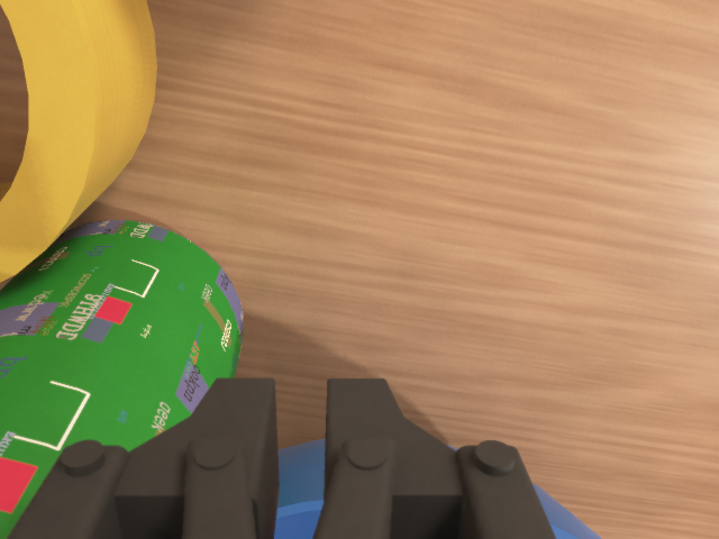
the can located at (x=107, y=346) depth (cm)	12.5
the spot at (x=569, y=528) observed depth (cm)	15.5
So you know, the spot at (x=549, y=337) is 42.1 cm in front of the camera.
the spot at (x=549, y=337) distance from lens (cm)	42.1
